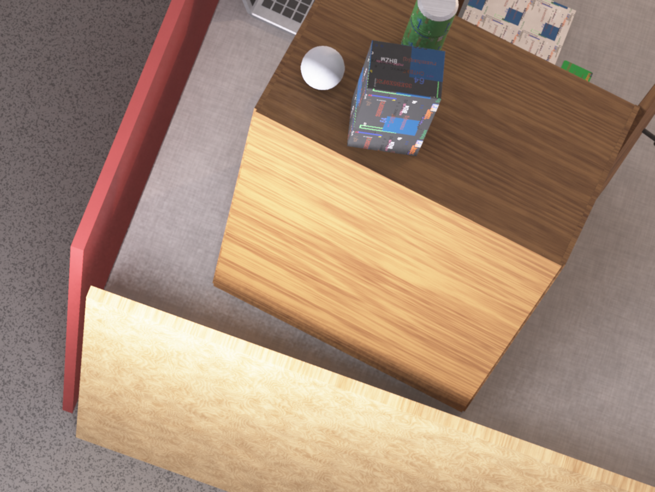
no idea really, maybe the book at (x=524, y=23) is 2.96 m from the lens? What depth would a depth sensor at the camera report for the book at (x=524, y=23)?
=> I'd estimate 3.49 m.
